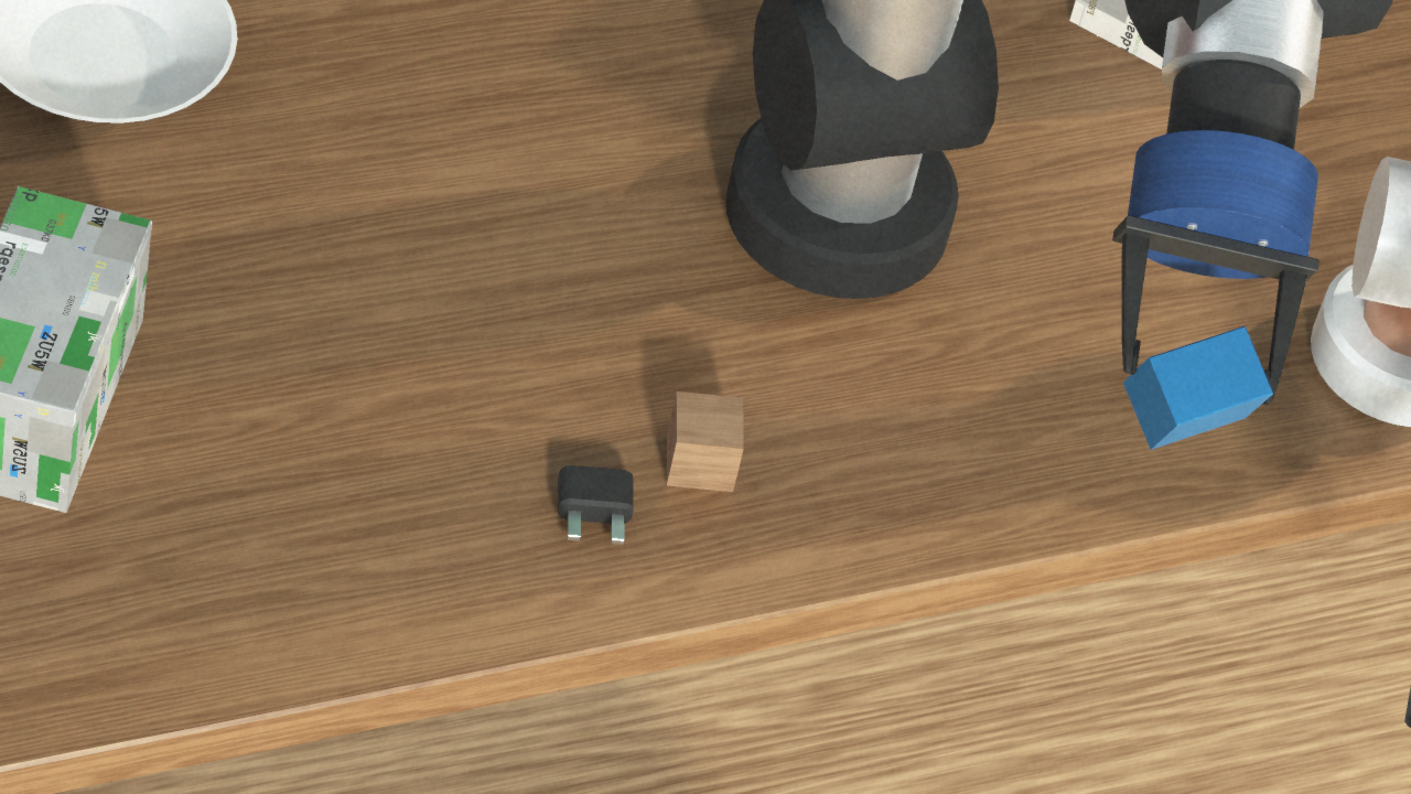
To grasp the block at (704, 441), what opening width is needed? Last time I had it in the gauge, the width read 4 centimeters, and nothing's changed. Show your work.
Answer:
Physical span = 4.0 cm (given)
No estimate is needed, so the answer is 4.0 cm.
